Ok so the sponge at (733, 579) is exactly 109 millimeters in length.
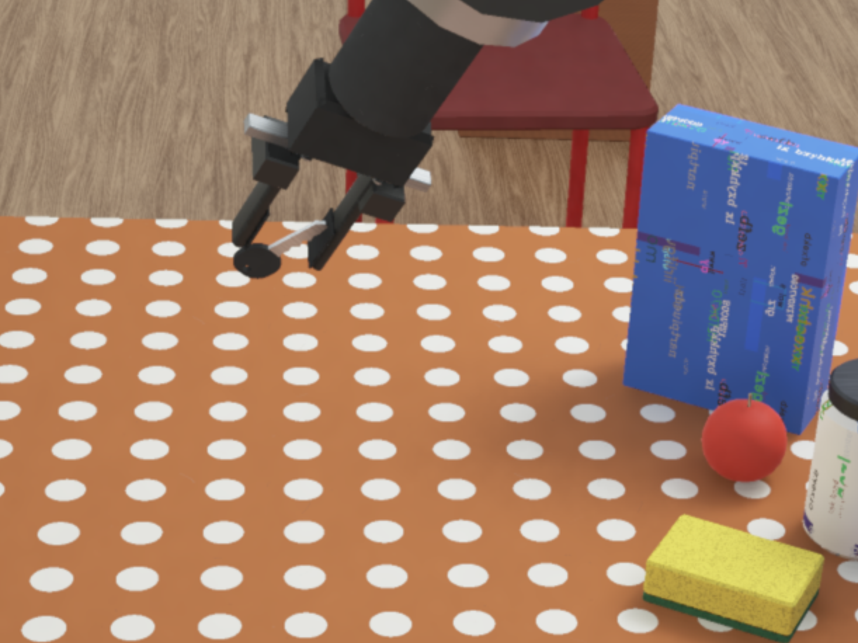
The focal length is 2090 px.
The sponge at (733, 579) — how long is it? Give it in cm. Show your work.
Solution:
Physical size = 10.9 cm (as stated)
There's nothing to calculate: the length is 10.9 cm.
